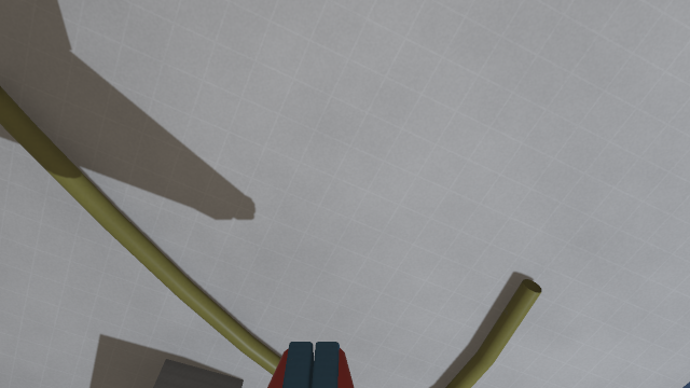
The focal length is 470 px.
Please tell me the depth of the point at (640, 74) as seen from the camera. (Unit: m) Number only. 0.118
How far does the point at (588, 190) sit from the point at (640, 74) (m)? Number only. 0.033
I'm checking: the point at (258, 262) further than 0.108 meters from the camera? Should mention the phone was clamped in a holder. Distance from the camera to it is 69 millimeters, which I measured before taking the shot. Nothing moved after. No
